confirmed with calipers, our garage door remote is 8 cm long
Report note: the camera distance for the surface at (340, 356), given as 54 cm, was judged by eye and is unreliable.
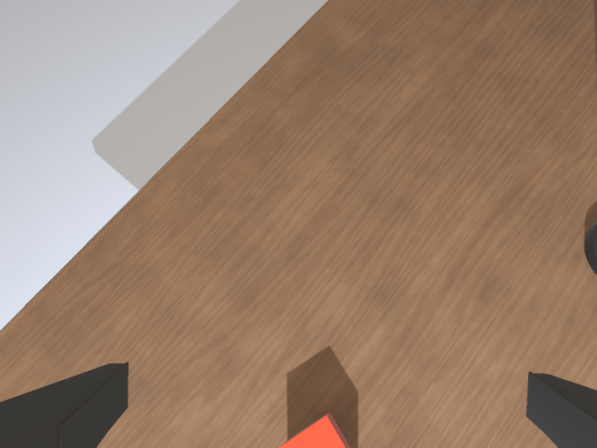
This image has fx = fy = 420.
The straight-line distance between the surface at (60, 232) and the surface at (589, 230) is 156 cm.
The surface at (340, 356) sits 44 cm from the camera.
